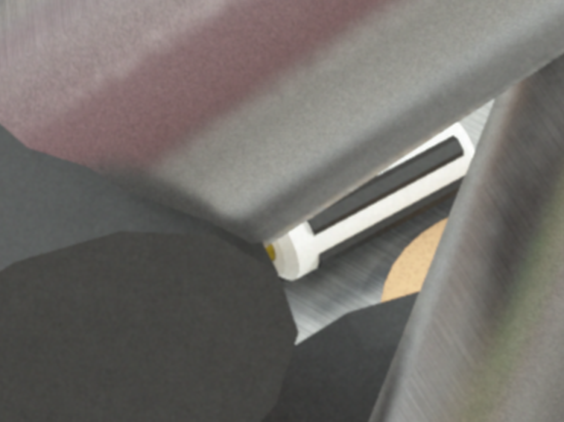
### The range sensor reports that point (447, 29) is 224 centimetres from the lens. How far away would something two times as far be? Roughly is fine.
That would be 448 centimetres.

